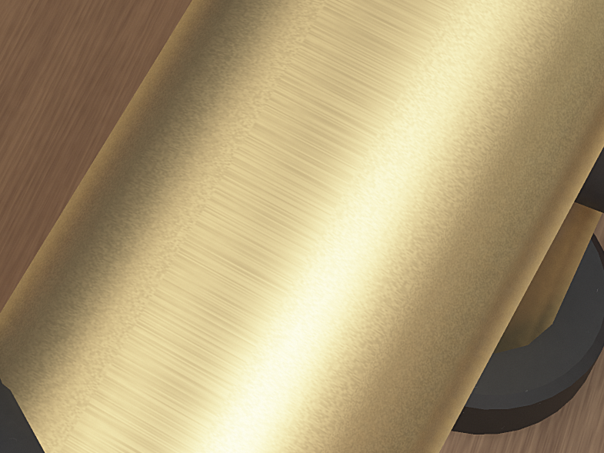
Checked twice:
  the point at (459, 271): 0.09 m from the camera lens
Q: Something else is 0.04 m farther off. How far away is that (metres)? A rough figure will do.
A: 0.13 m
